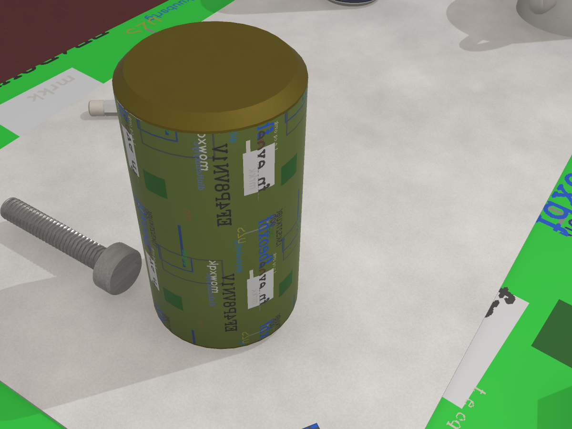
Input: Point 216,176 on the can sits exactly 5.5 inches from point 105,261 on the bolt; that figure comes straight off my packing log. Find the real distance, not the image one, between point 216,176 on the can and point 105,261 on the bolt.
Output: 5.5 inches
